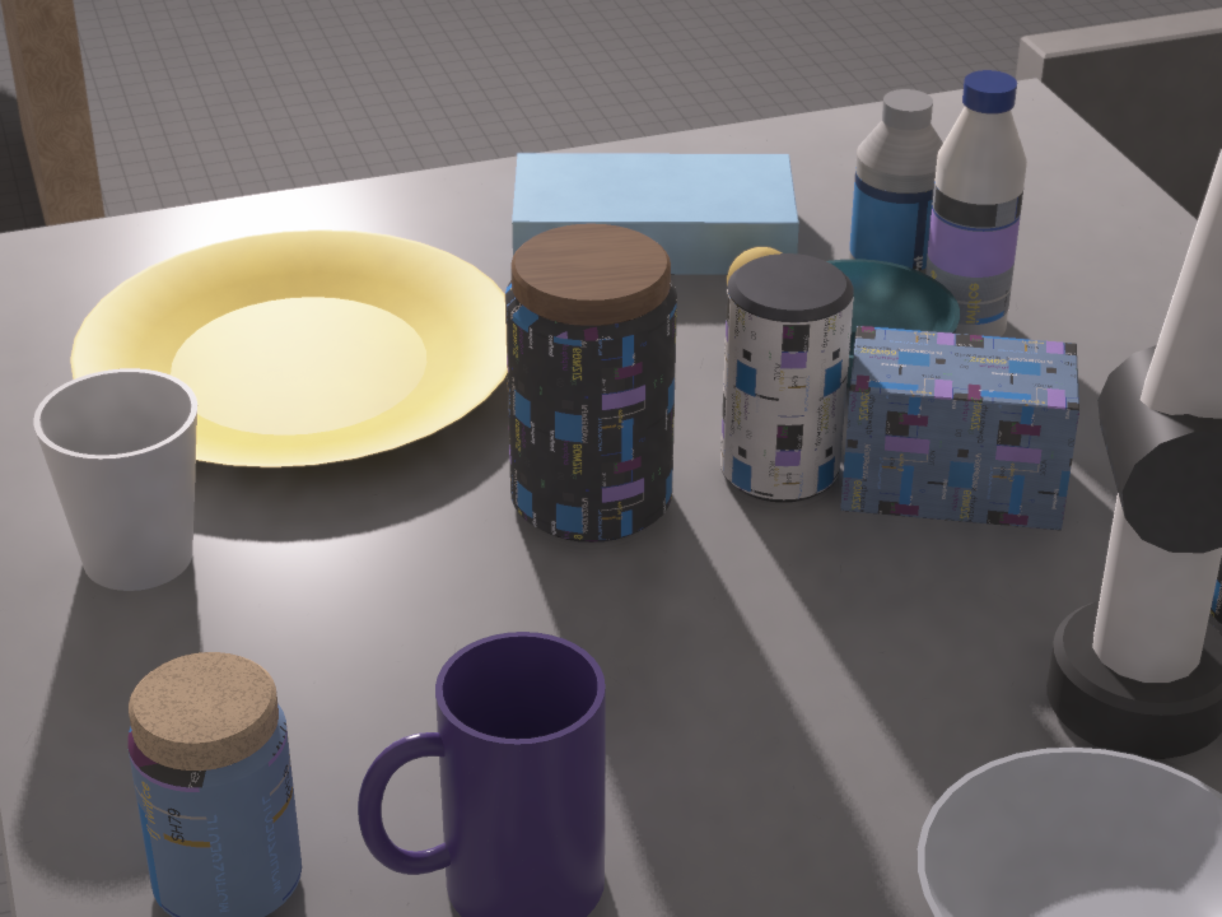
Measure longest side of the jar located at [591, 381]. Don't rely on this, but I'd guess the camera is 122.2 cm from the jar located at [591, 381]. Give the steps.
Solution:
Distance from the camera: about 114.0 cm
Endpoints: (591, 224), (591, 541)
Apparent span = 541 - 224 = 317 px
Focal length: about 2190 px
Actual span = distance from the camera * apparent span / focal length = 114.0 * 317 / 2190 = 16.5 cm
